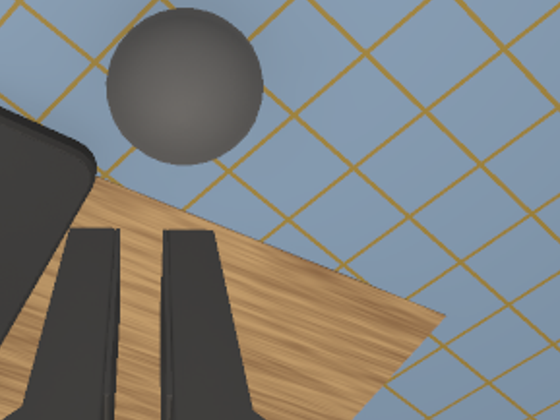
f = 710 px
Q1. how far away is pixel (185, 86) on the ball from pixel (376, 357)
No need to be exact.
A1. Around 16 centimetres.

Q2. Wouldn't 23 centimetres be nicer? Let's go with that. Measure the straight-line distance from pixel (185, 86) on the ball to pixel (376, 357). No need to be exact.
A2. Around 16 centimetres.

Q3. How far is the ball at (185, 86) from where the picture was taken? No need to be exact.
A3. Around 17 centimetres.

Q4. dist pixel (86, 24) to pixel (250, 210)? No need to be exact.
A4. Around 8 centimetres.

